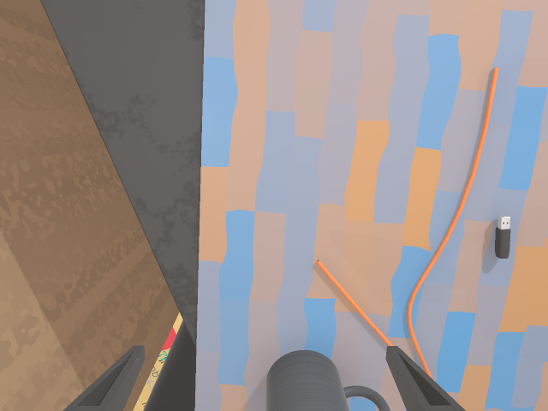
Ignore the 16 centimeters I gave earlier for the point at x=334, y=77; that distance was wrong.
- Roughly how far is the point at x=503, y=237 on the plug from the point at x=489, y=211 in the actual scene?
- 2.7 centimeters.
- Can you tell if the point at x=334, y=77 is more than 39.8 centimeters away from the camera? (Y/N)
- N.
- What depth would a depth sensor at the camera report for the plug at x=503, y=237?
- 35.9 centimeters.
